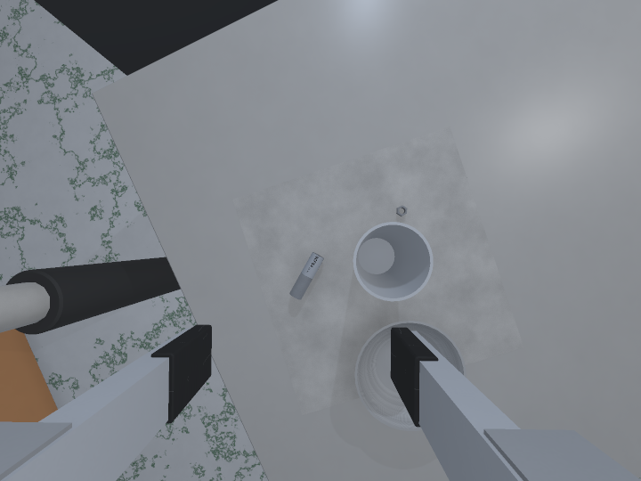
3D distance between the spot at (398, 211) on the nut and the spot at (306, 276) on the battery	15 centimeters.
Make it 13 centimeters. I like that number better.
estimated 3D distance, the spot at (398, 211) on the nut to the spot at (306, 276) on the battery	15 centimeters.
